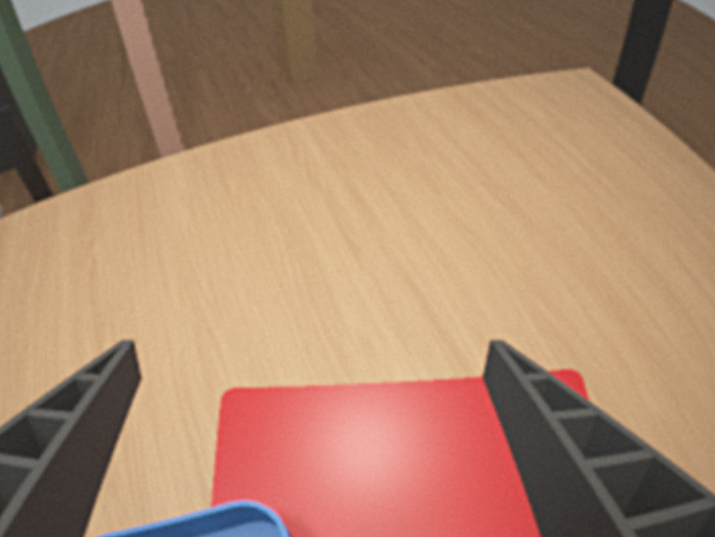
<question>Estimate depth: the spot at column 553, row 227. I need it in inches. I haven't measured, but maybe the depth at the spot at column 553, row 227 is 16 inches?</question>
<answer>19 inches</answer>
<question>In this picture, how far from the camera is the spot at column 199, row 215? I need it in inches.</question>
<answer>19.6 inches</answer>
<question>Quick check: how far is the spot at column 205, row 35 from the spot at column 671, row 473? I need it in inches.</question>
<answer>115.9 inches</answer>
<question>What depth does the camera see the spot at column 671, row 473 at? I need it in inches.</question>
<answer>2.6 inches</answer>
